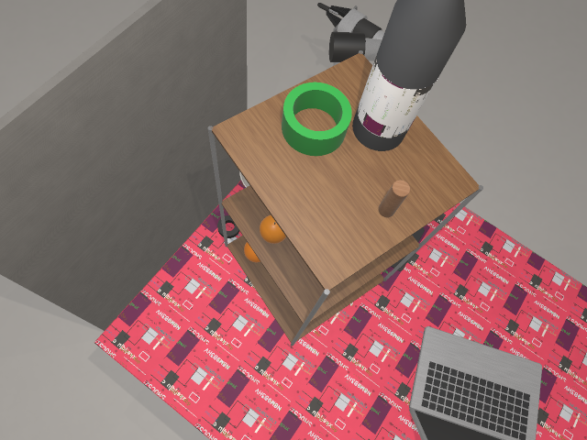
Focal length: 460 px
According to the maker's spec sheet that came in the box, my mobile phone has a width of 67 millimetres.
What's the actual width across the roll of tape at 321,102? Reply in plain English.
Probably around 100 millimetres.
